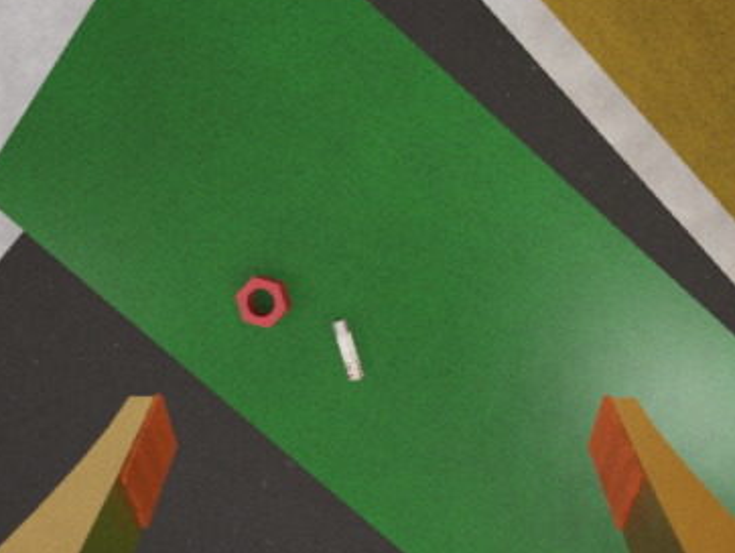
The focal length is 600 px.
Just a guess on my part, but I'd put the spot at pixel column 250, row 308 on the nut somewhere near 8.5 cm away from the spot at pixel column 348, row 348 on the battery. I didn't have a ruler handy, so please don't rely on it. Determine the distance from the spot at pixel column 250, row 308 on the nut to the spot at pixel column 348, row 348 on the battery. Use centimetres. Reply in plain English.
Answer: I'd say 7.5 cm.
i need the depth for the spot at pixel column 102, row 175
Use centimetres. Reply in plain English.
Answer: It's 44.4 cm away.
